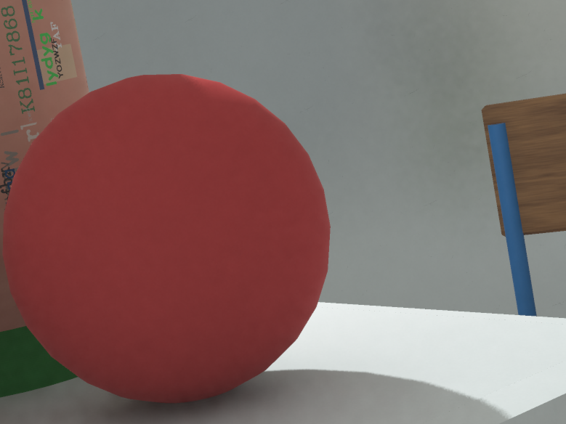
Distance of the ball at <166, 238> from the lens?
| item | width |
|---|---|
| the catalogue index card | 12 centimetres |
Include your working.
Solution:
True span: about 6.4 cm
Edges: (3, 238), (329, 238)
Span in pixels = 329 - 3 = 326 px
Focal length: about 1440 px
Depth = focal length * true span / span in pixels = 1440 * 6.4 / 326 = 28.3 cm
